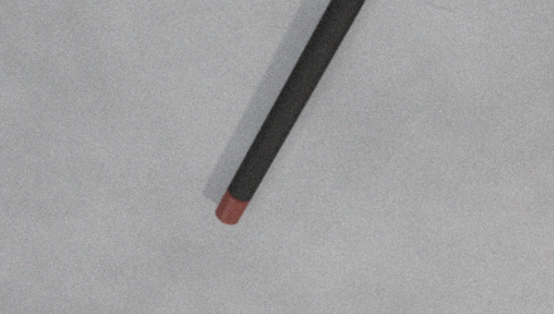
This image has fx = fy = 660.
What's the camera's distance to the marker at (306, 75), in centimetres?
The depth at the marker at (306, 75) is 24.3 cm.

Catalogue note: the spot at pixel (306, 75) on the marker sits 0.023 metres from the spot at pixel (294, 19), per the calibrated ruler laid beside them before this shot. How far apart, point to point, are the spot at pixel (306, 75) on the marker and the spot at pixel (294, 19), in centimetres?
A straight line from the spot at pixel (306, 75) on the marker to the spot at pixel (294, 19) would be 2.3 cm long.

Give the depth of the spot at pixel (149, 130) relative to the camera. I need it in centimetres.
The z-distance from the camera to the spot at pixel (149, 130) is 29.3 cm.

